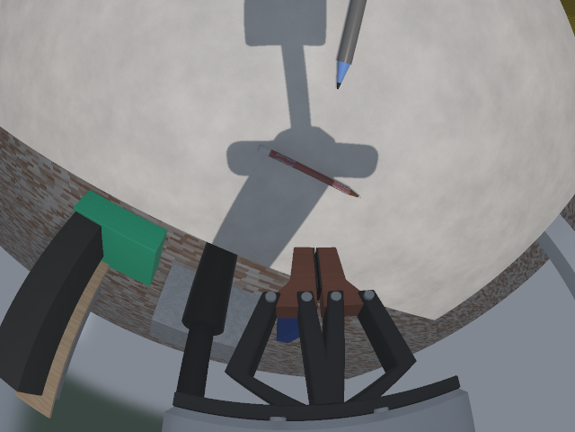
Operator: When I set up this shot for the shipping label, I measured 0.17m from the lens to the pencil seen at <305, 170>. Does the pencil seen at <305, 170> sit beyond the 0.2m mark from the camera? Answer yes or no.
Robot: no
